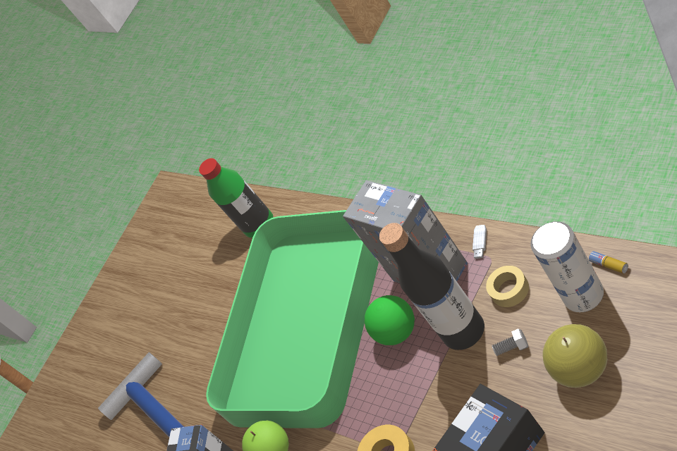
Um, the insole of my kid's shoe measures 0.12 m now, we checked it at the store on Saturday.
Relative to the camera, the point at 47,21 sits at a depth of 4 m.
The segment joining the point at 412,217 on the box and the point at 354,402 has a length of 0.3 m.
